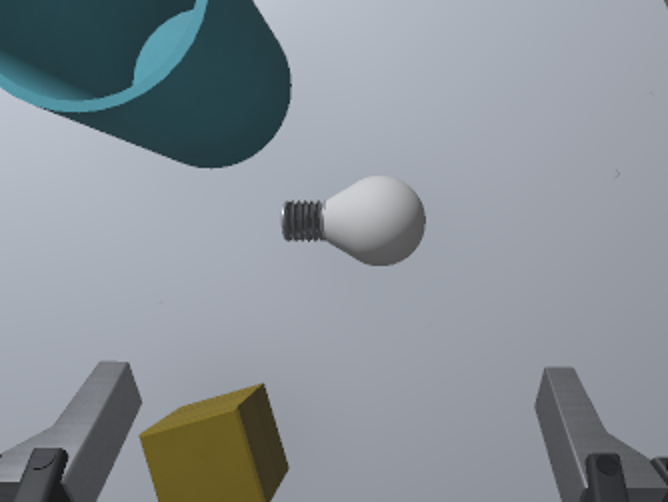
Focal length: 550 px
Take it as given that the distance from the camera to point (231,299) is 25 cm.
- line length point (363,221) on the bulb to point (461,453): 11.3 cm
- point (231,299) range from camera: 25 cm
